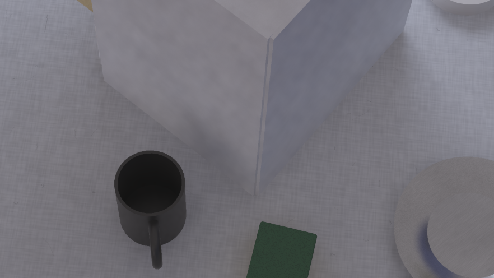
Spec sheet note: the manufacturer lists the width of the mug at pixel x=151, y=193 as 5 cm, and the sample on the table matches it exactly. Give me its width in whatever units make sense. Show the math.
Real span = 5.0 cm (from the question)
Answer: 5.0 cm
